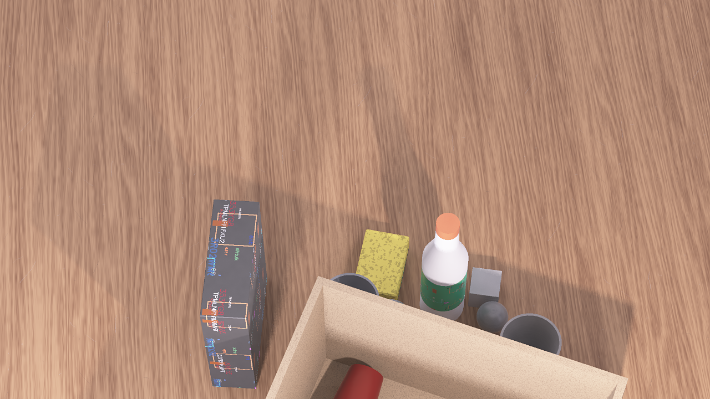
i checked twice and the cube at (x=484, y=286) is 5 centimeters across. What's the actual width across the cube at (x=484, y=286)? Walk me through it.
True size = 5.0 cm (your figure)
There's nothing to calculate: the width is 5.0 cm.
